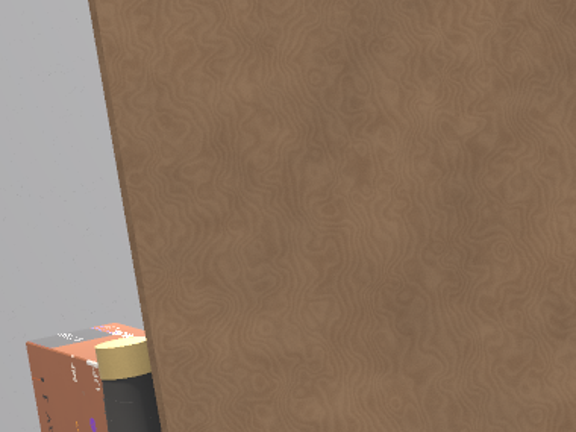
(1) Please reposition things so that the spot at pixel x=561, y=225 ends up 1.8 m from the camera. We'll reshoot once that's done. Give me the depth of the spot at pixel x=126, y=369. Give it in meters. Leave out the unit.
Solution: 2.41
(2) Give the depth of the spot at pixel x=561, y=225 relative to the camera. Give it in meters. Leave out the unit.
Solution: 2.08
